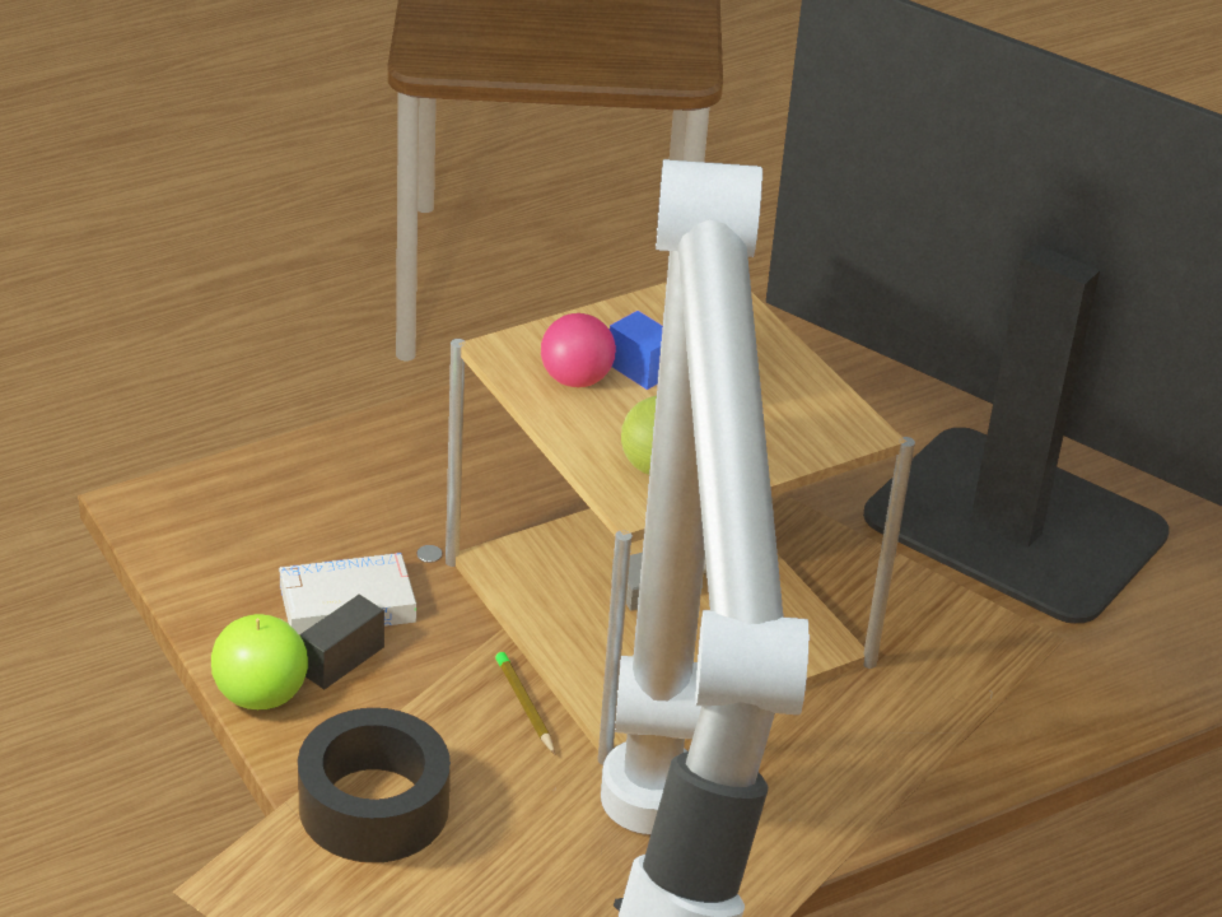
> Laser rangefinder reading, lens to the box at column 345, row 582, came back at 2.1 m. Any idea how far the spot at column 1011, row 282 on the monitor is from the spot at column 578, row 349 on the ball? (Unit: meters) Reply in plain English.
I get 0.39 m.
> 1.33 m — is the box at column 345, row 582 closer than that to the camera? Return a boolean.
false
